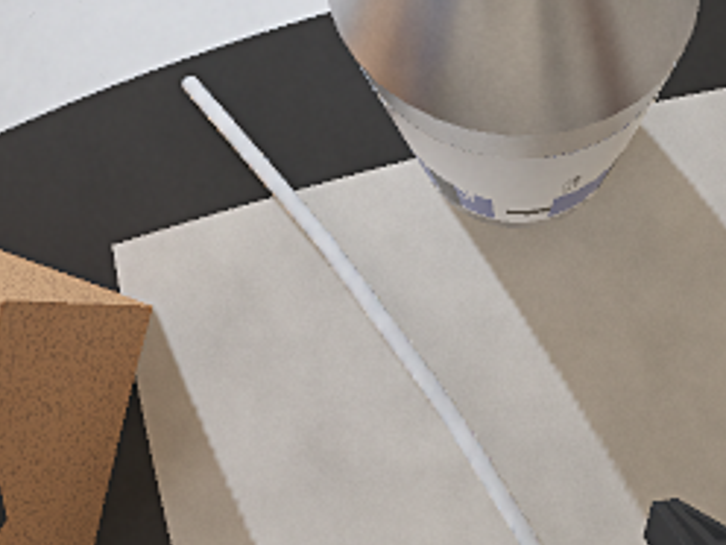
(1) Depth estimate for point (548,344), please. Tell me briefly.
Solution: Point (548,344) is at a depth of 0.209 metres.
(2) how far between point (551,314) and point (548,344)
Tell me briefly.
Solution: The straight-line distance between point (551,314) and point (548,344) is 0.009 metres.
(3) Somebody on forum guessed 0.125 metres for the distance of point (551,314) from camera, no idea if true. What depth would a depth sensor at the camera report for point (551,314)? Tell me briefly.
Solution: The camera depth at point (551,314) is 0.209 metres.
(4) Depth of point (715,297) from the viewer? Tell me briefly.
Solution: The distance between the lens and point (715,297) is 0.198 metres.
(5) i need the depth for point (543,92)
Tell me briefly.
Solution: The camera is separated from point (543,92) by 0.097 metres.
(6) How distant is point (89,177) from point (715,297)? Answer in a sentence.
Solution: Measured point to point, point (715,297) and point (89,177) are 0.227 metres apart.
